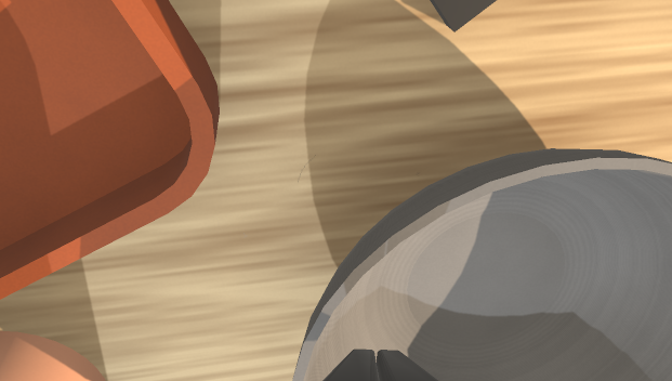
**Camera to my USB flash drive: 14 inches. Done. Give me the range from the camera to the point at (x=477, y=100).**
7.1 inches.

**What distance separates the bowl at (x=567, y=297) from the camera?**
8.7 inches.

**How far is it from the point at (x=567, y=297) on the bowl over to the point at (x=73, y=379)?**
7.2 inches.

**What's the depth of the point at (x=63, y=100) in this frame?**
6.4 inches.

